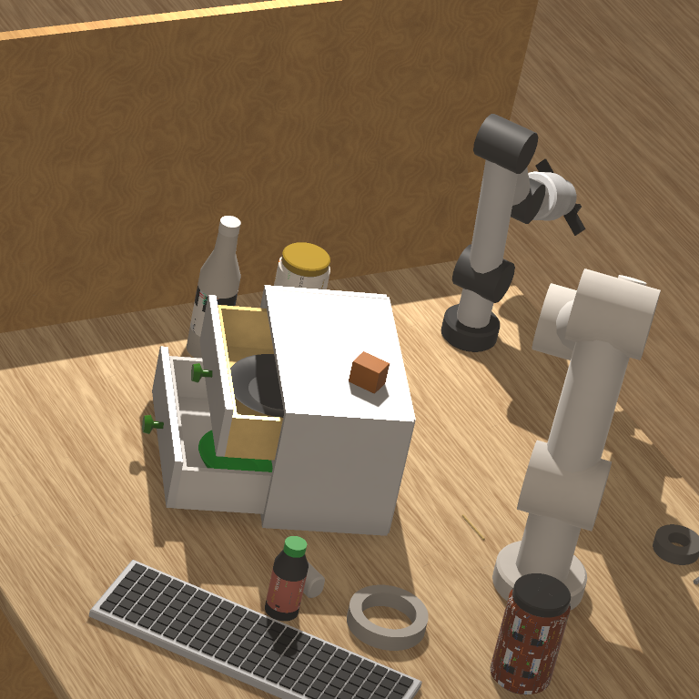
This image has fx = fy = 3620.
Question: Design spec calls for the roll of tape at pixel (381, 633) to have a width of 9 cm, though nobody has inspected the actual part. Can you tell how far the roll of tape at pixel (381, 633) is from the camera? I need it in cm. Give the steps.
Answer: Physical size ≈ 10.7 cm
Edges: (348, 608), (425, 627)
Apparent size = sqrt((425 - 348)^2 + (627 - 608)^2) = 79 px
Depth = focal length * physical size / apparent size = 3620 * 10.7 / 79 = 490.3 cm
